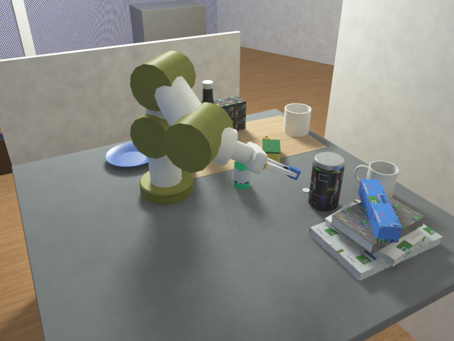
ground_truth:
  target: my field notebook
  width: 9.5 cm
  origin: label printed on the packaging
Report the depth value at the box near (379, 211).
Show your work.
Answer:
True size ~ 5.5 cm
Opposite edges: (366, 215), (391, 206)
Apparent size = sqrt((391 - 366)**2 + (215 - 206)**2) = 27 px
Focal length ~ 420 px
Distance = focal length * true size / apparent size = 420 * 5.5 / 27 = 85.6 cm
